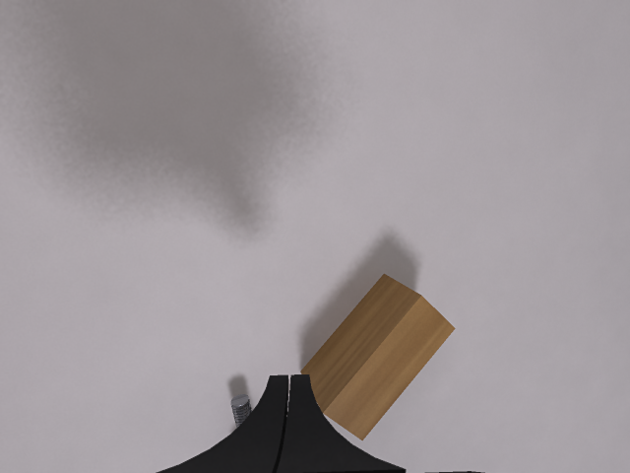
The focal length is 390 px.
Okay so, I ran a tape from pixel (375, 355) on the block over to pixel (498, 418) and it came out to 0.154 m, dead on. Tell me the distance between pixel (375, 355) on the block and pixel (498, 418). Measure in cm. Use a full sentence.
The 3D distance between pixel (375, 355) on the block and pixel (498, 418) comes to 15.4 cm.

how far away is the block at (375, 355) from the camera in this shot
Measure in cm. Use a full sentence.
The block at (375, 355) has a depth from the camera of 18.9 cm.

